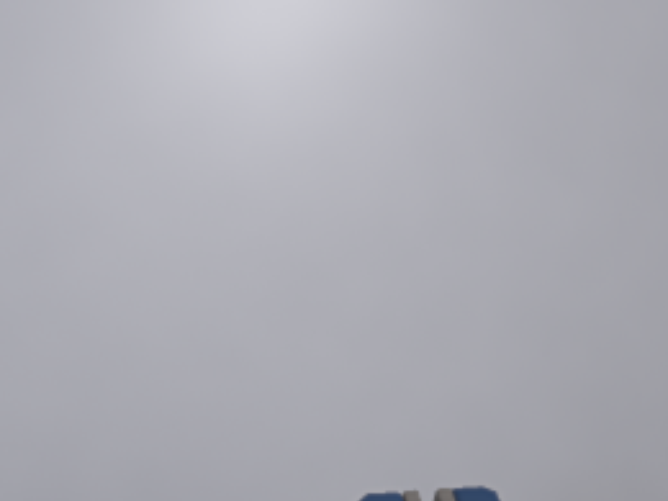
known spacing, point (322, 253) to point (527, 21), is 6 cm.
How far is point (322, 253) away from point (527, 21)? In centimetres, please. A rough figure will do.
Measured in 3D, the distance from point (322, 253) to point (527, 21) is 6 cm.
